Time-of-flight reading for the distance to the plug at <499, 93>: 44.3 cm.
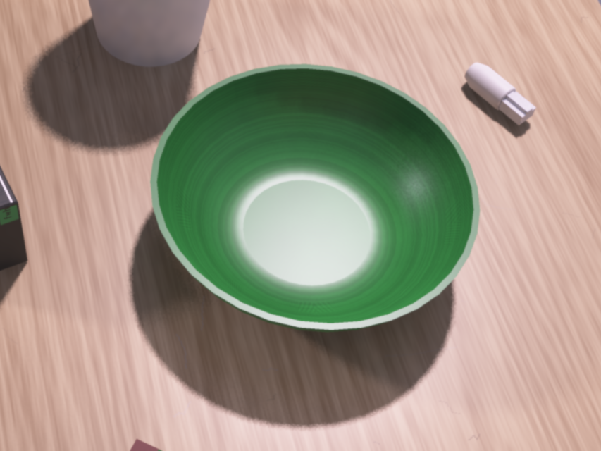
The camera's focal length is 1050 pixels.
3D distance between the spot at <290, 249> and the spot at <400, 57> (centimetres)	11.8
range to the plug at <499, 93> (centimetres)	44.3
